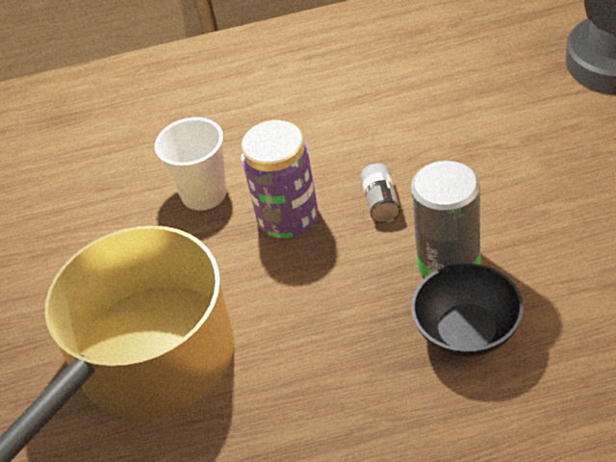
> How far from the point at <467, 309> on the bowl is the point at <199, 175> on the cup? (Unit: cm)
32.8 centimeters.
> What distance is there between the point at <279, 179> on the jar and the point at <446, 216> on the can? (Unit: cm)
18.5 centimeters.
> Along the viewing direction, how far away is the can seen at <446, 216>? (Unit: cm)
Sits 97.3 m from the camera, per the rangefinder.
I think there's been a mix-up: it looks like 97.3 centimeters, not 97.3 m.
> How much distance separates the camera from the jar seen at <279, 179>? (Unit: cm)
105.6 centimeters.
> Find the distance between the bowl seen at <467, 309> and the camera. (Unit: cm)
102.8 centimeters.
